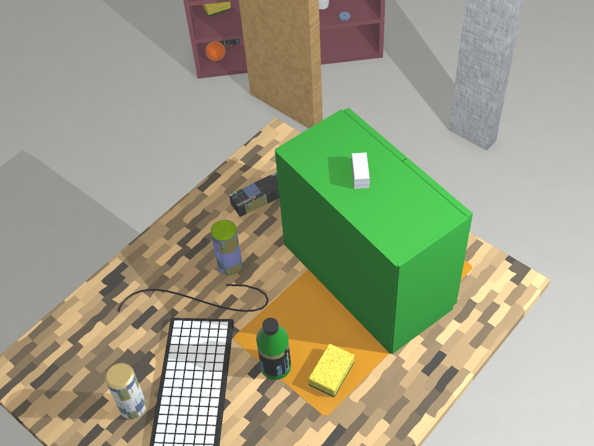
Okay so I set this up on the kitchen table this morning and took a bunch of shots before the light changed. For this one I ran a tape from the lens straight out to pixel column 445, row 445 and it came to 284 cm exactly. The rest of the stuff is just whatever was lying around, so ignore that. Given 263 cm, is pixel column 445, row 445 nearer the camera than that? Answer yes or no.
No.
